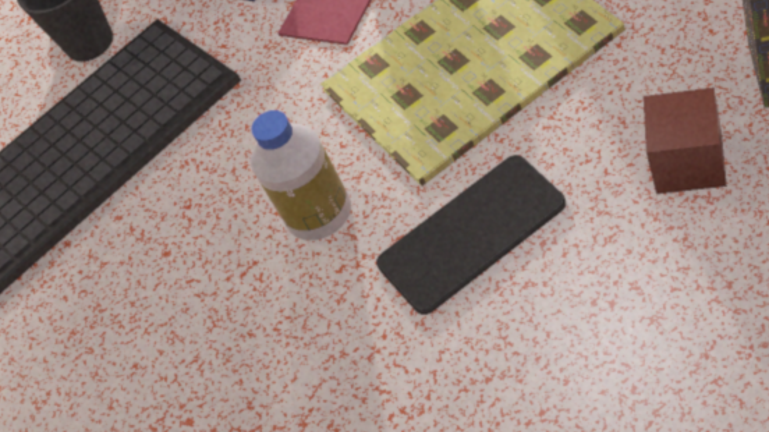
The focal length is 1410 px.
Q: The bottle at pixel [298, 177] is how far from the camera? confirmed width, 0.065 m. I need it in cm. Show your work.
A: Real size = 6.5 cm, as given
Edges: (265, 191), (327, 157)
Apparent size = √((327 - 265)² + (191 - 157)²) = 71 px
Depth = focal length · real size / apparent size = 1410 · 6.5 / 71 = 129.1 cm
